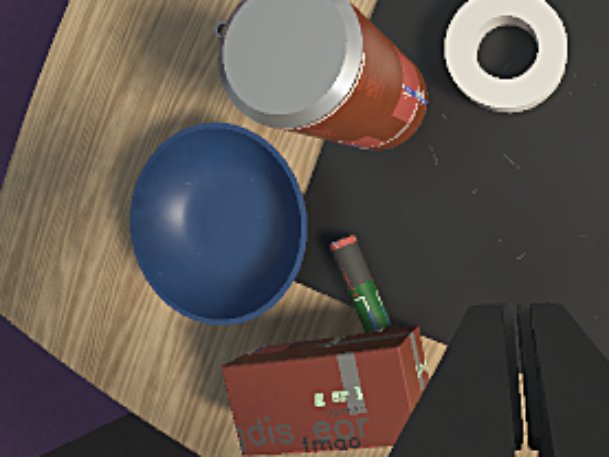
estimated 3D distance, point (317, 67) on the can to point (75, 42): 26 centimeters
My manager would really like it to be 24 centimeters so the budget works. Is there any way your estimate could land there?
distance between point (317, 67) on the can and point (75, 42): 26 centimeters
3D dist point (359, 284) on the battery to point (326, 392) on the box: 6 centimeters
